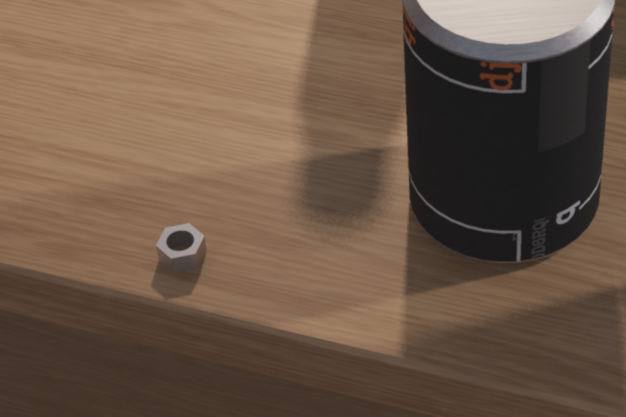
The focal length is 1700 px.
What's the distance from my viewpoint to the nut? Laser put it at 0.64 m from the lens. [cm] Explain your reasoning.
Depth = 64.0 cm, as given
No estimate is needed, so the answer is 64.0 cm.
